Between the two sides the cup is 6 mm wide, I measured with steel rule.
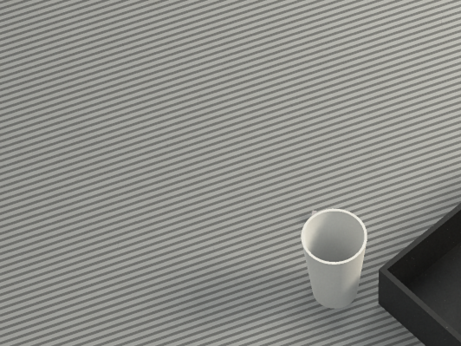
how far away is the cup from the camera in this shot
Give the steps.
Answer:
6 mm can't be right, so I'll go by the picture.
Real size: about 6.5 cm
Endpoints: (305, 258), (362, 258)
Size in the image = 362 - 305 = 57 px
Focal length: about 3390 px
Distance from the camera = focal length * real size / size in the image = 3390 * 6.5 / 57 = 386.6 cm
